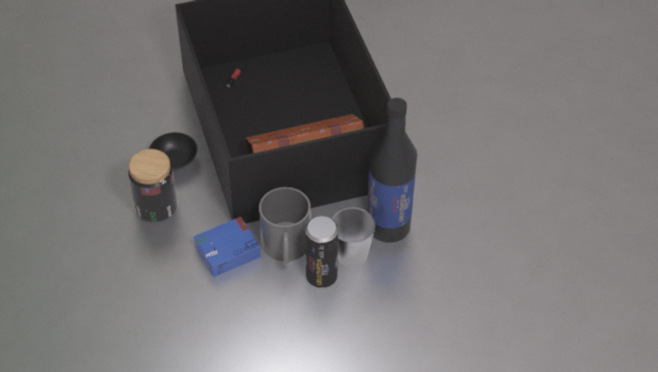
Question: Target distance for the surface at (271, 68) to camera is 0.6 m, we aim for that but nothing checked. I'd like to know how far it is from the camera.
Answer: 2.3 m

